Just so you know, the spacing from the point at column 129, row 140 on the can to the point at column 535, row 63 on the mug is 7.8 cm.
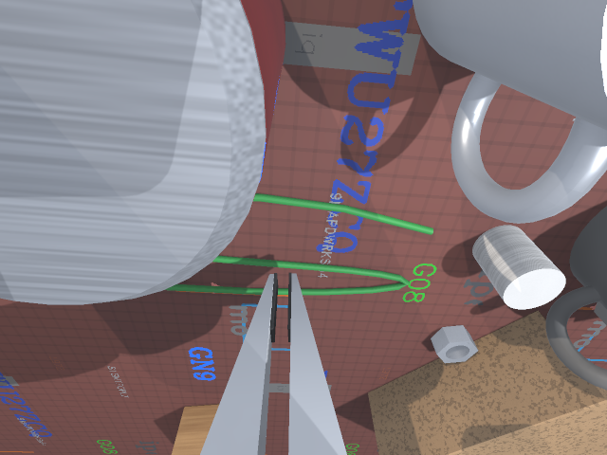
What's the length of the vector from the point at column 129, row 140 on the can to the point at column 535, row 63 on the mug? 7.8 cm
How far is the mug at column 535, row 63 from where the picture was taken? ~6.7 cm
